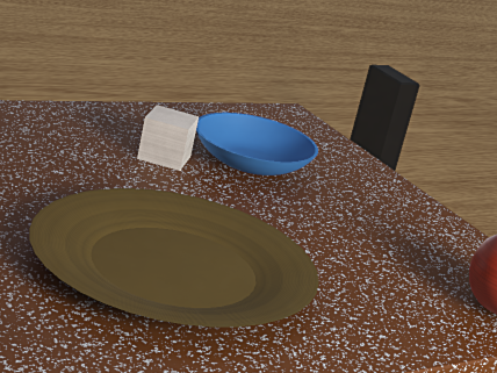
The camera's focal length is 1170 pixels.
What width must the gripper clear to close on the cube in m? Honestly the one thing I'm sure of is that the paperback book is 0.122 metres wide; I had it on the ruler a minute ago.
0.049 metres
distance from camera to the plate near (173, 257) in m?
0.969 metres
